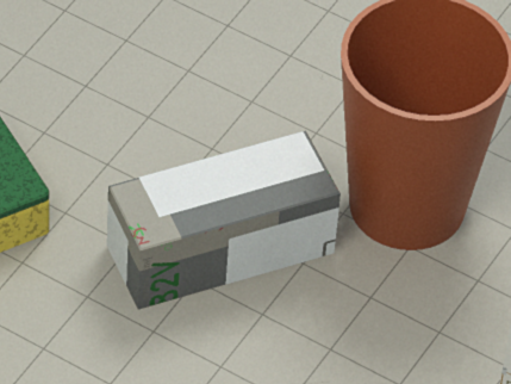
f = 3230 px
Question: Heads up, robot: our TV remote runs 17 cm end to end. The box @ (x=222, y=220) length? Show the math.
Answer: Distance from the camera: about 153.0 cm
Endpoints: (110, 251), (336, 186)
Span in pixels = sqrt((336 - 110)^2 + (251 - 186)^2) = 235 px
Actual span = distance from the camera * span in pixels / focal length = 153.0 * 235 / 3230 = 11.1 cm
